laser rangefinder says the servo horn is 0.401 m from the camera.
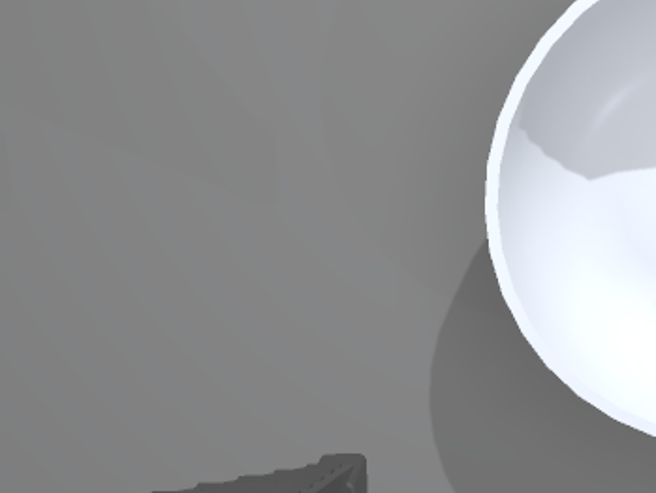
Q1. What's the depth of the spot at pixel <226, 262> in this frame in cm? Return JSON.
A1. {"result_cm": 22.7}

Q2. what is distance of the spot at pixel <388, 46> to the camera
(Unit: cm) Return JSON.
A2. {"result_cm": 21.2}

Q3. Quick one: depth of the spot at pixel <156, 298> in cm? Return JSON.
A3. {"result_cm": 23.3}

